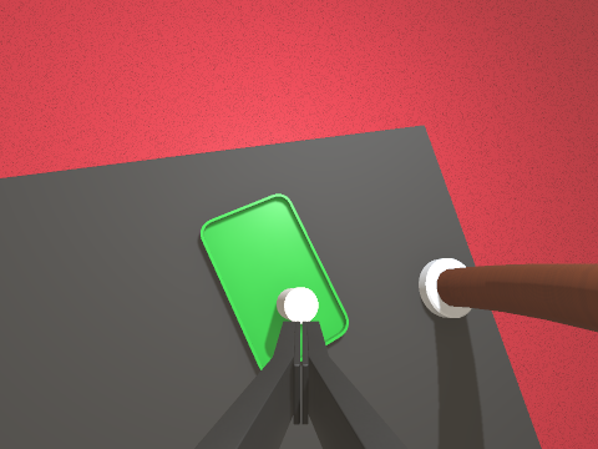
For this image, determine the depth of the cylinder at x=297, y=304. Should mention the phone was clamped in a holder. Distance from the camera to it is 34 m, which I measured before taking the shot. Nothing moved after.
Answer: Roughly 33.5 cm. The 34 m figure must have the wrong number or unit.
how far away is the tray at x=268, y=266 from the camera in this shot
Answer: 39.7 cm
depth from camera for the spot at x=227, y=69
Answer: 120.8 cm
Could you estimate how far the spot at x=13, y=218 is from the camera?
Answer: 34.8 cm
